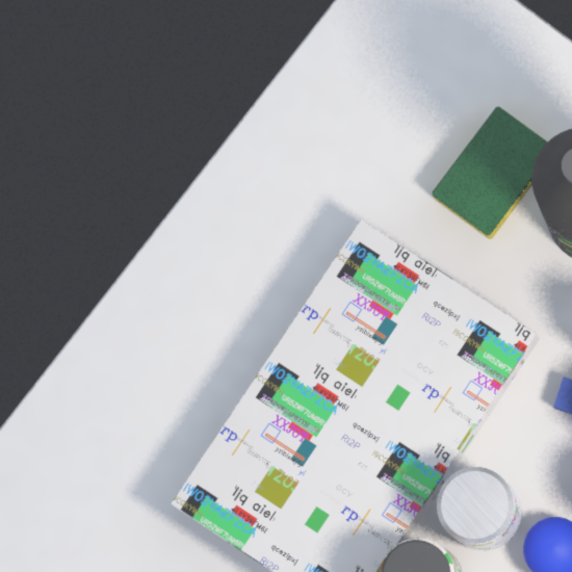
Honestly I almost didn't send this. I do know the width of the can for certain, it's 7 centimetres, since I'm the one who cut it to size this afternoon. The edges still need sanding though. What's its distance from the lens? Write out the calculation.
Physical size ≈ 7.0 cm (given)
Opposite edges: (448, 478), (509, 539)
Apparent size = √((509 - 448)² + (539 - 478)²) = 86 px
Focal length ≈ 4060 px
Depth = focal length × physical size / apparent size = 4060 × 7.0 / 86 = 330.5 cm
